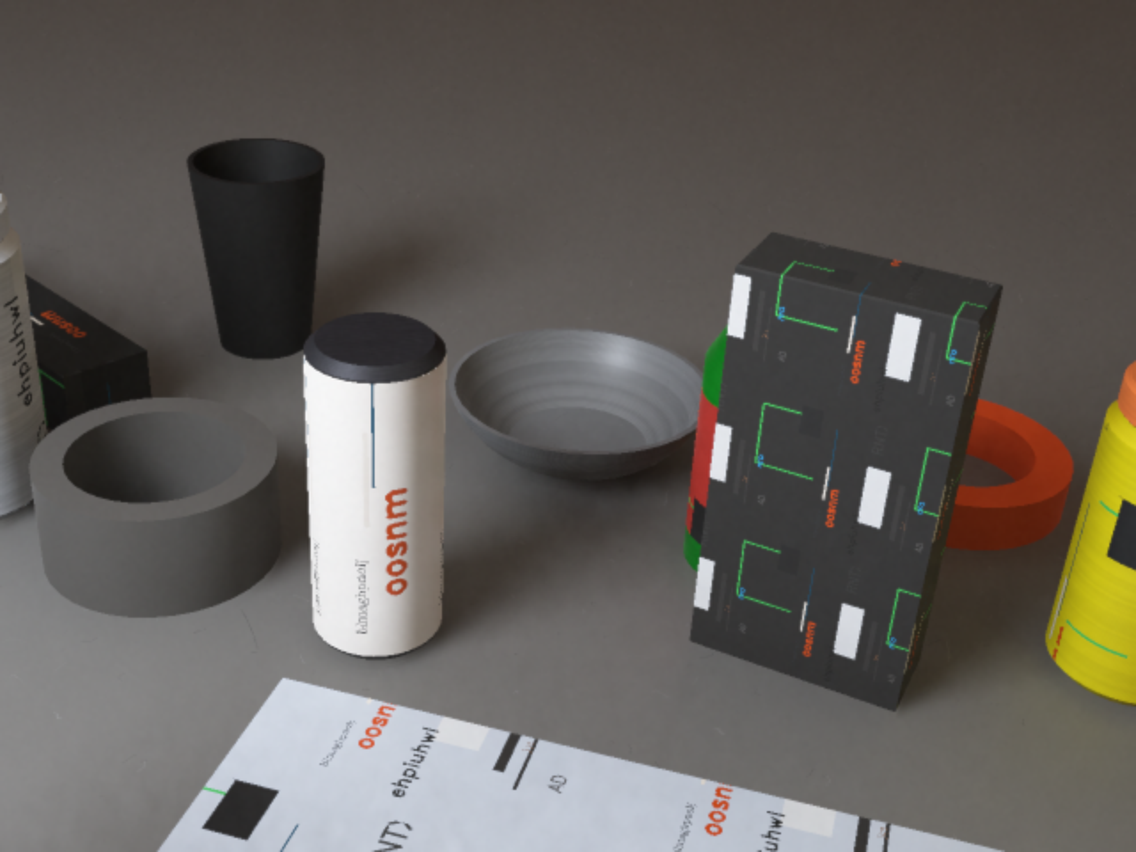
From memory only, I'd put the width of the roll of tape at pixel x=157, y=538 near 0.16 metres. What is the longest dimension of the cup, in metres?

0.12 metres

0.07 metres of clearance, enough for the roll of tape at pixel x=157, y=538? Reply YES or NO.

NO

